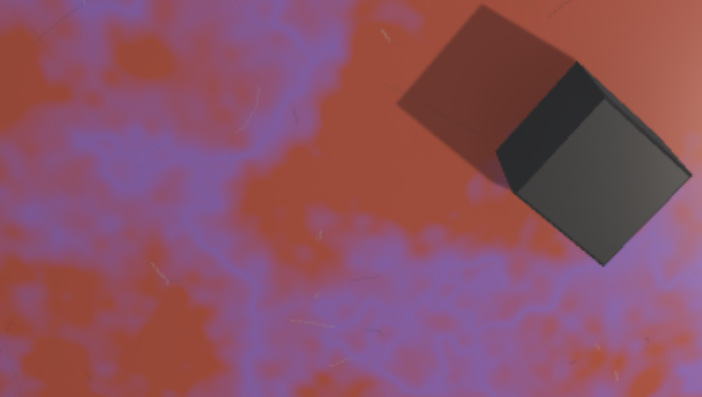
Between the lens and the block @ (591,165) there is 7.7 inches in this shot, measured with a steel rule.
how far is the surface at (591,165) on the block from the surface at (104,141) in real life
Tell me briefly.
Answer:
4 inches
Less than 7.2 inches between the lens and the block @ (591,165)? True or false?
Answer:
False
